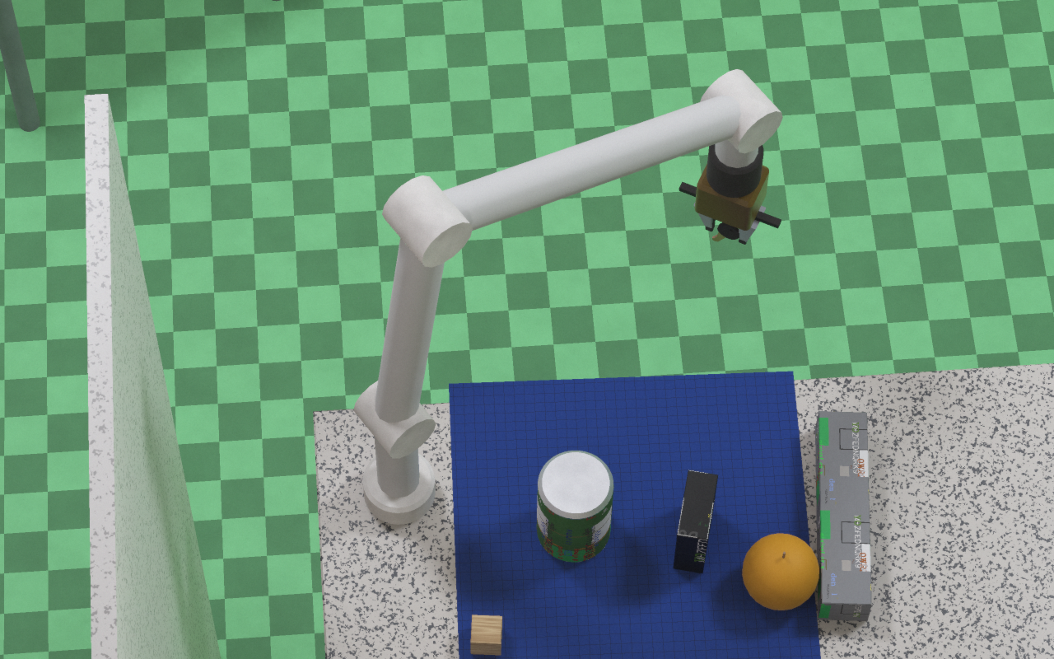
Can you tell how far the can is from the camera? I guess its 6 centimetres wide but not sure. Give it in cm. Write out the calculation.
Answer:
True size ≈ 7.3 cm
Endpoints: (537, 506), (612, 506)
Apparent size = 612 − 537 = 75 px
Focal length ≈ 3150 px
Depth = focal length × true size / apparent size = 3150 × 7.3 / 75 = 306.6 cm
